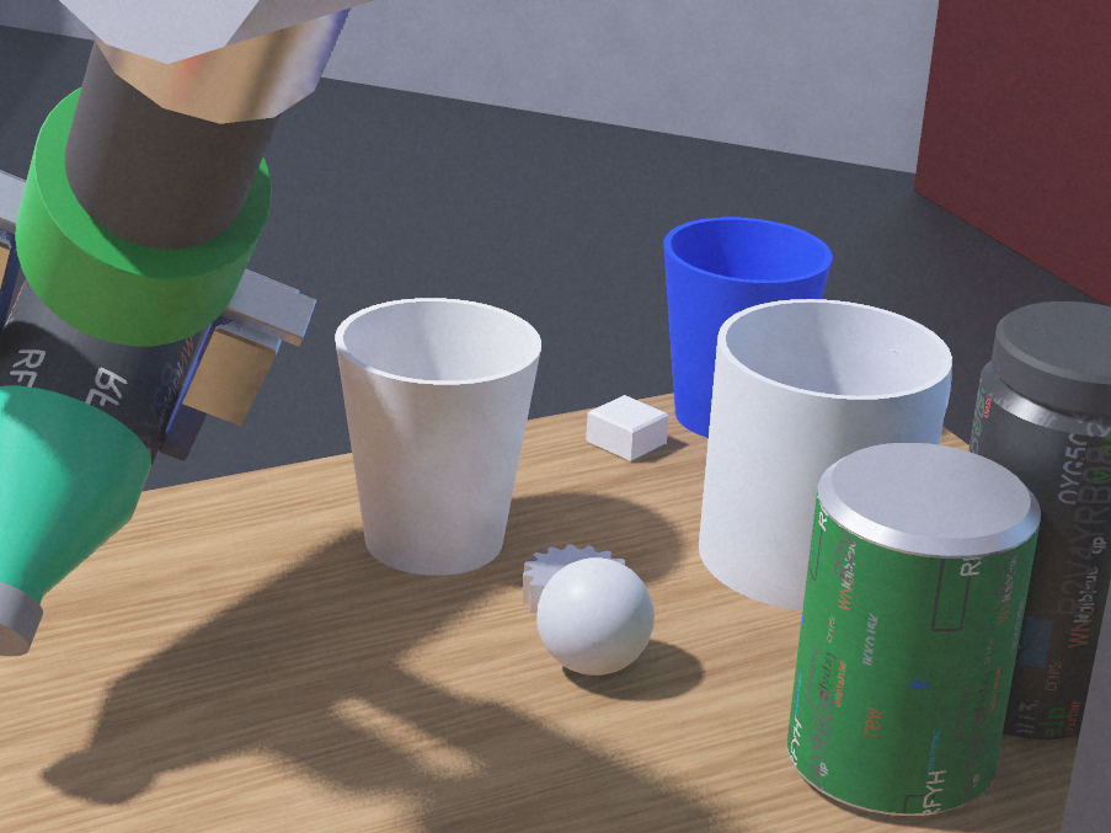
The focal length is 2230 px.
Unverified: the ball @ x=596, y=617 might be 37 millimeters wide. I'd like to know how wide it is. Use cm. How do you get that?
Distance ≈ 80.2 cm
Edges: (538, 616), (653, 616)
Size in pixels = 653 - 538 = 115 px
Physical size = distance · size in pixels / focal length = 80.2 · 115 / 2230 = 4.1 cm
